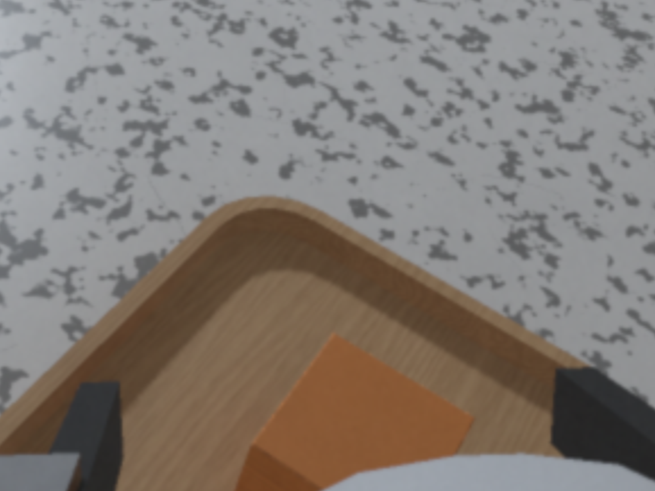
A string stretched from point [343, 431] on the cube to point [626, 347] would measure 15.4 cm.
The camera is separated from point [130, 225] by 30.7 cm.
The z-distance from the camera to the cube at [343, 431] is 21.5 cm.
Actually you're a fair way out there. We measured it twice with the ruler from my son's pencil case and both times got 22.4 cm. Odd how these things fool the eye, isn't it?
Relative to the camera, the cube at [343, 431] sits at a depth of 22.4 cm.
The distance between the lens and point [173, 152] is 35.2 cm.
